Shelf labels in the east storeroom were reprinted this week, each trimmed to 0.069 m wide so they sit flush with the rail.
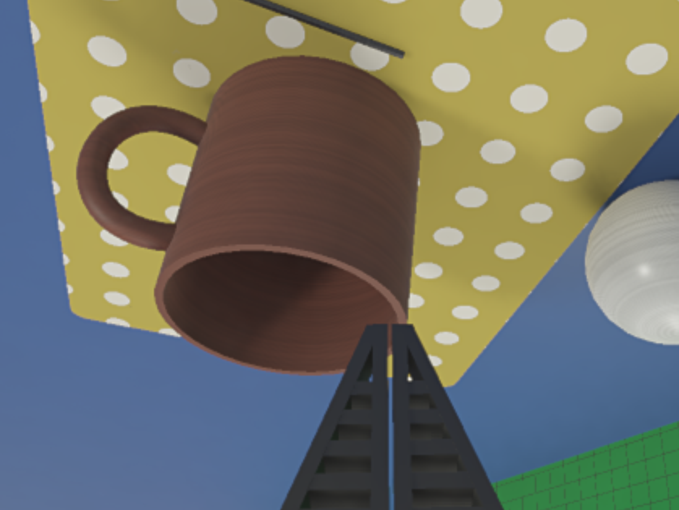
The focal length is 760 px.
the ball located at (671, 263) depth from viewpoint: 0.27 m
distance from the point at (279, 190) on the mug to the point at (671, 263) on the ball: 0.15 m
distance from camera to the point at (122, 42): 0.29 m
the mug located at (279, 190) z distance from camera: 0.25 m
